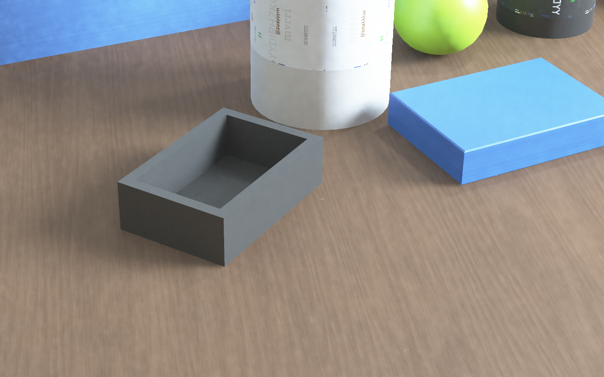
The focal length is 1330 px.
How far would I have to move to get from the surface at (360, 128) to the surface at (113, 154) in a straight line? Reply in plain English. Roughly 15 cm in a straight line.
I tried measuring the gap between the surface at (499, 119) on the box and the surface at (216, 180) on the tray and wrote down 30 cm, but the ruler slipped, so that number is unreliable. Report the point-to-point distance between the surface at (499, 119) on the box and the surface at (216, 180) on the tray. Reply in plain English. About 16.9 cm apart.
